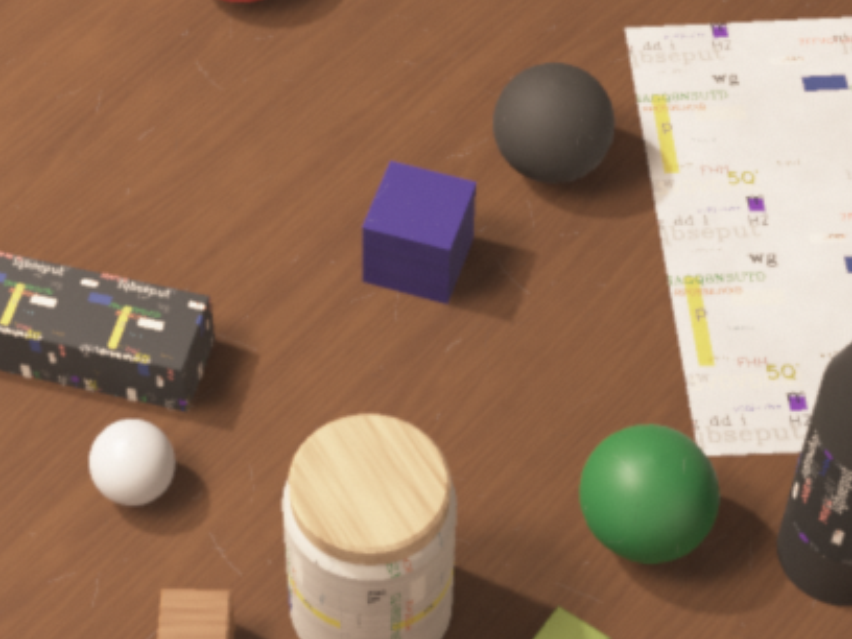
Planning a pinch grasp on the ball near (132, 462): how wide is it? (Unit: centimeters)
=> 4.2 cm
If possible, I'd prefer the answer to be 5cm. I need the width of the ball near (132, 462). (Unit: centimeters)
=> 4.2 cm
